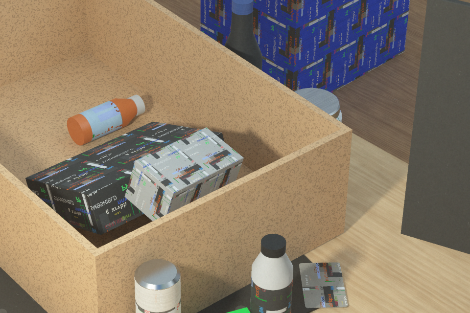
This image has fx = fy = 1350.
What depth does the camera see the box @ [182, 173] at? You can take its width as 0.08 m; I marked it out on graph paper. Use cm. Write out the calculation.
Physical size ≈ 8.0 cm (as stated)
Edges: (168, 144), (195, 200)
Apparent size = sqrt((195 - 168)^2 + (200 - 144)^2) = 62 px
Distance from the camera = focal length * physical size / apparent size = 1350 * 8.0 / 62 = 174.2 cm
